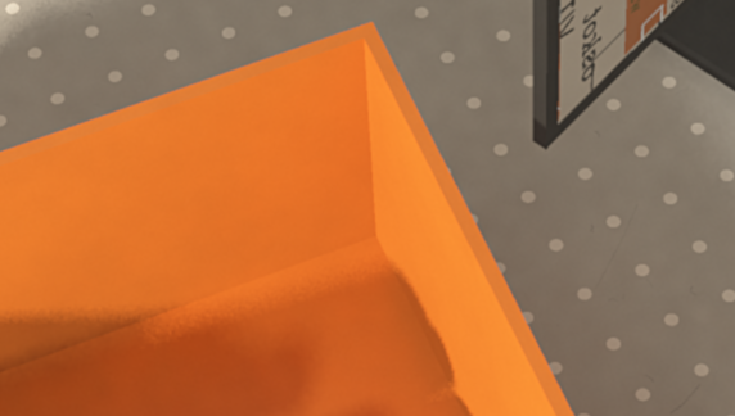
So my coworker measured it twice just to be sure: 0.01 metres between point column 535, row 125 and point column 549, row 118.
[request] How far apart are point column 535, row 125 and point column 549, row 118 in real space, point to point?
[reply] 0.01 metres
